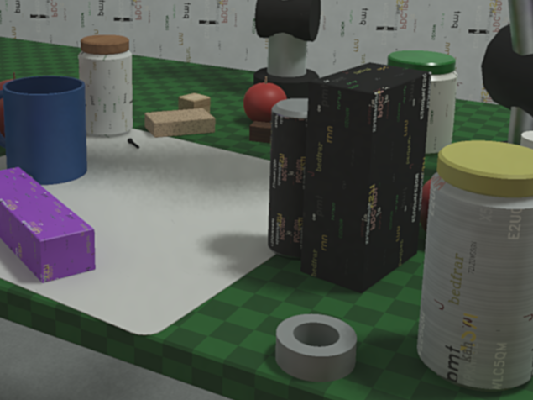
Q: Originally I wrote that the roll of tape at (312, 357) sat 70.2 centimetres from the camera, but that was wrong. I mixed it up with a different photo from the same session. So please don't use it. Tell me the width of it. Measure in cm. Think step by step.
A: Depth ≈ 55.7 cm
Endpoints: (276, 346), (355, 349)
Size in the image = √((355 - 276)² + (349 - 346)²) = 79 px
Focal length ≈ 830 px
Physical size = depth × size in the image / focal length = 55.7 × 79 / 830 = 5.3 cm
